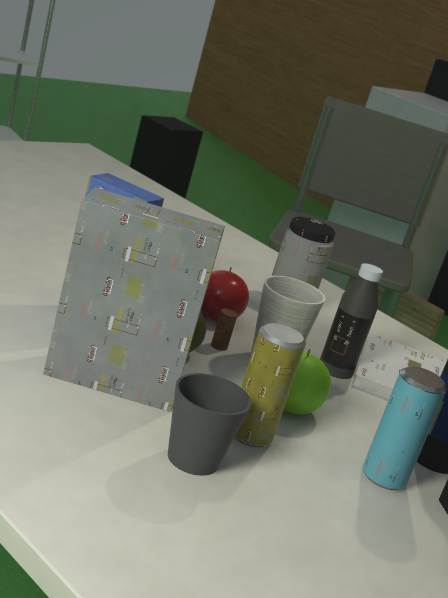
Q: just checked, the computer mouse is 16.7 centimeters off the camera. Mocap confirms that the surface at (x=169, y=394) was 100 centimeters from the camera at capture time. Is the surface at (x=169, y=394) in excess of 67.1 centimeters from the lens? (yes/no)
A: Yes.
